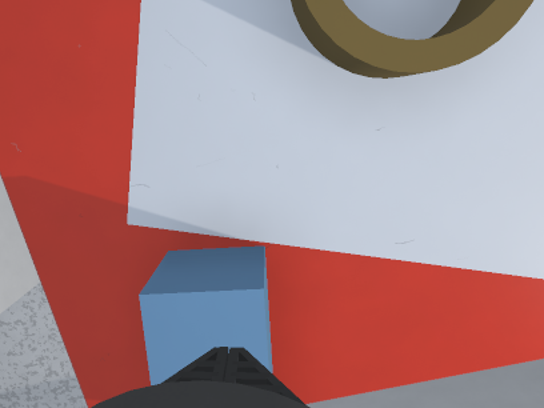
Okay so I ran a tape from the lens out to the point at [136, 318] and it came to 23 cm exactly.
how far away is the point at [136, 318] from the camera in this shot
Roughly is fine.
23 cm

